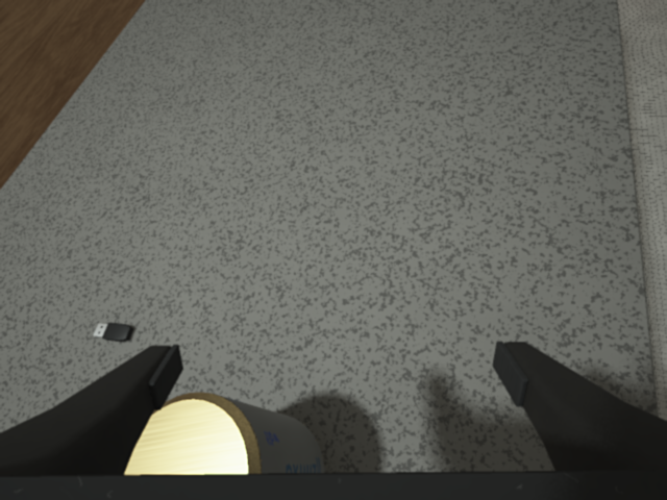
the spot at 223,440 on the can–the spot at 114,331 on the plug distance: 22.6 cm
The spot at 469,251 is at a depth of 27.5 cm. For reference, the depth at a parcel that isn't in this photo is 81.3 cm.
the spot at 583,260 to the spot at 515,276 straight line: 4.4 cm
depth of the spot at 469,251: 27.5 cm
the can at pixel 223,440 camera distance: 15.4 cm
